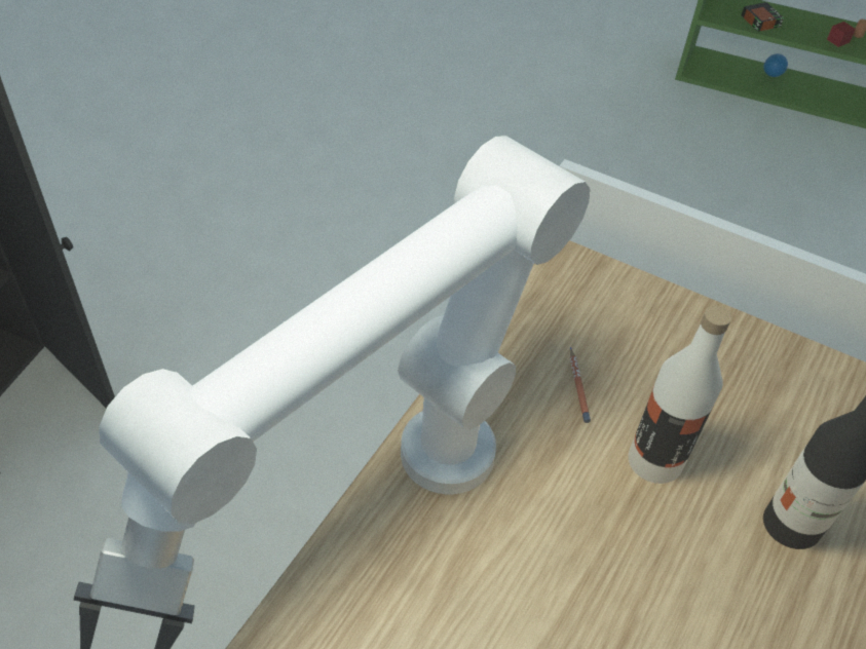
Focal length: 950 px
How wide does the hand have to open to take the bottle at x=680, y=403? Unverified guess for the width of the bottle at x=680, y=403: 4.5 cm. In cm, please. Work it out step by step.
Depth ≈ 117.0 cm
Edges: (657, 381), (712, 406)
Span in the image = √((712 − 657)² + (406 − 381)²) = 60 px
Actual span = depth × span in the image / focal length = 117.0 × 60 / 950 = 7.4 cm
